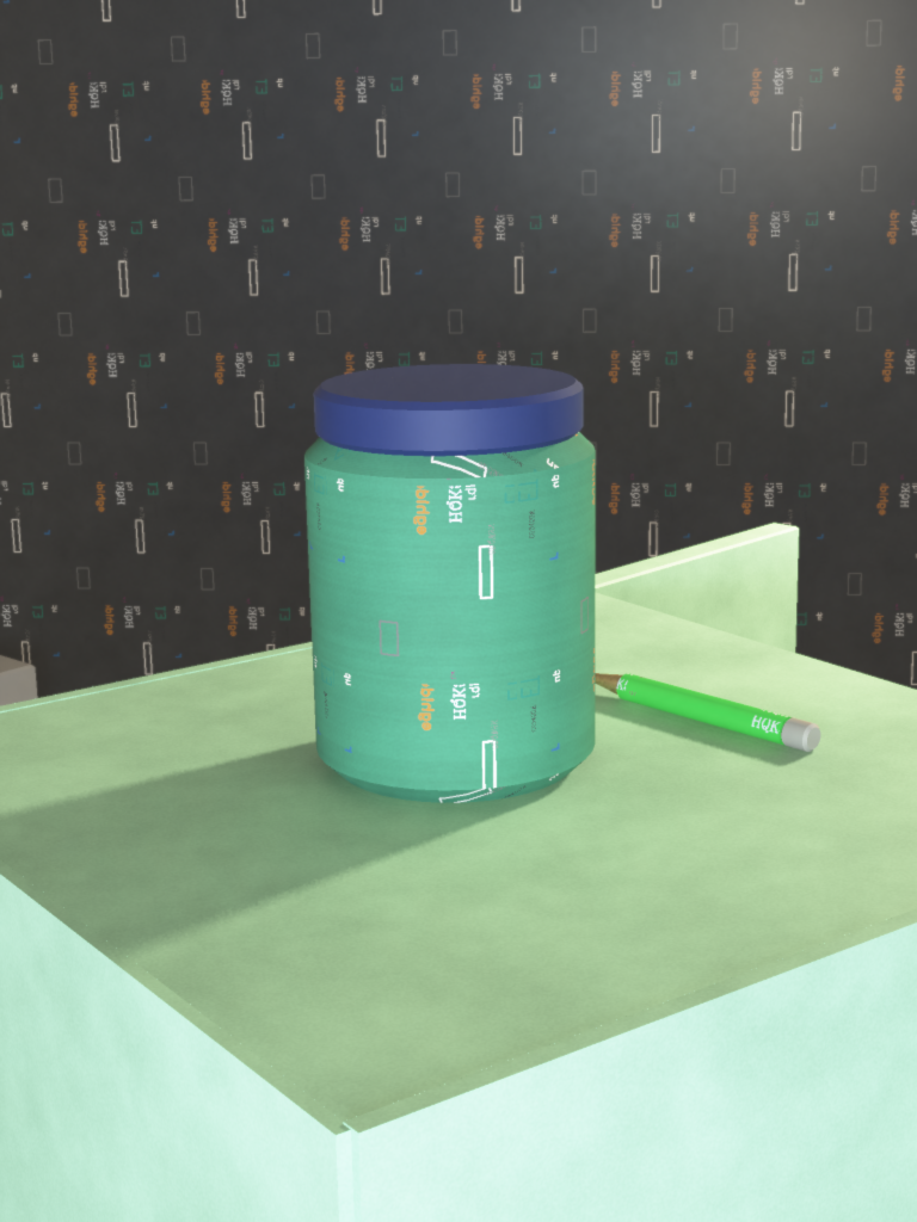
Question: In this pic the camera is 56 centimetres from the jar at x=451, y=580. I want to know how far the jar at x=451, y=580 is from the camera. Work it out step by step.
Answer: Distance from the camera = 56.0 cm (as stated)
No estimate is needed, so the answer is 56.0 cm.
